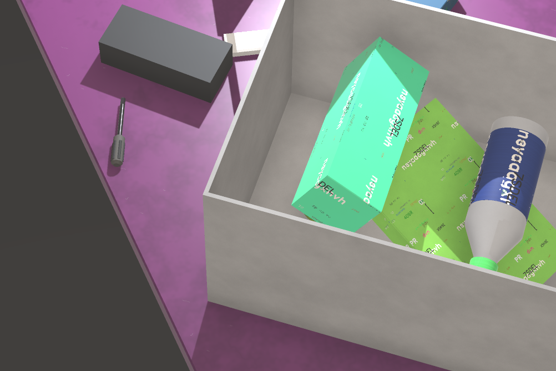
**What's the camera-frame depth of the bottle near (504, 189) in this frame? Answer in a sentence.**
That's 1.78 metres.

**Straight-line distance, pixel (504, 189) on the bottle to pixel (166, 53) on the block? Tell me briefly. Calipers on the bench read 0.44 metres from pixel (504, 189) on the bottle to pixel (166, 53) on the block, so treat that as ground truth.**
Straight line: 0.44 metres.

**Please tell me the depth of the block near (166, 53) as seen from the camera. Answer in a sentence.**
That's 1.93 metres.

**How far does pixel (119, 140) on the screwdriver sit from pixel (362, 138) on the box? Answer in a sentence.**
I get 0.34 metres.

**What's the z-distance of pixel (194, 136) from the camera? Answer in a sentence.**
The camera is 1.92 metres from pixel (194, 136).

